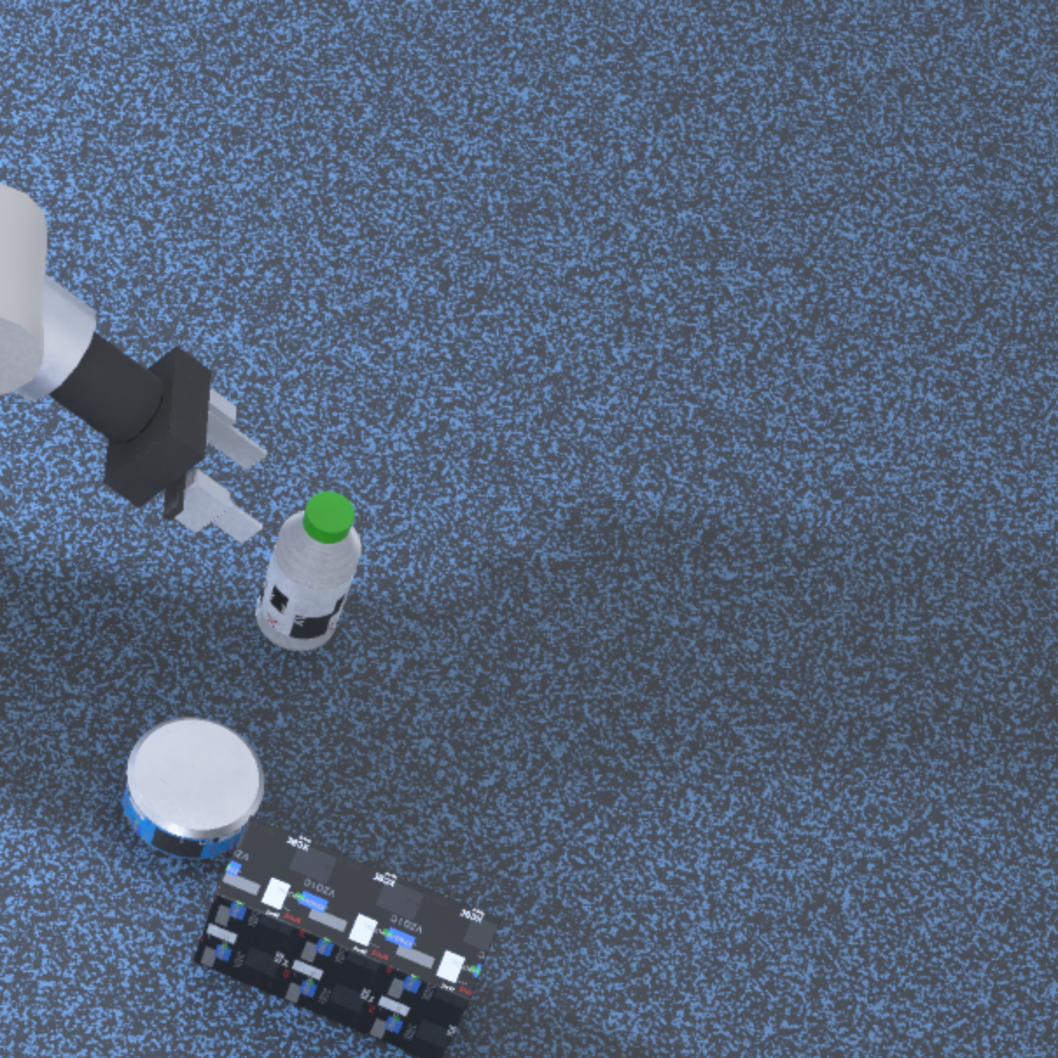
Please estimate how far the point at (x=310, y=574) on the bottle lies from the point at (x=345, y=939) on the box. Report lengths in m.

0.25 m

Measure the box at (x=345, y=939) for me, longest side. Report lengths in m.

0.16 m

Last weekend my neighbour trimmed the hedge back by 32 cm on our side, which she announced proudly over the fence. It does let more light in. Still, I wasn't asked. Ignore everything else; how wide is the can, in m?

0.08 m

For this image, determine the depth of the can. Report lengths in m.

2.42 m

